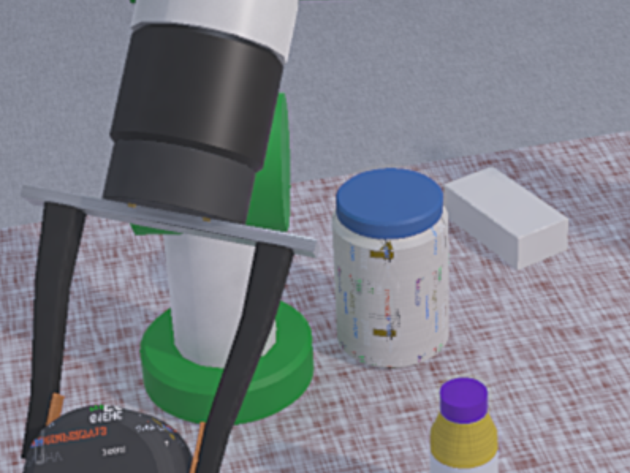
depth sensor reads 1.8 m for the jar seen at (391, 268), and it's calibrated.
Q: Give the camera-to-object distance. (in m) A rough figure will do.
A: 1.8 m
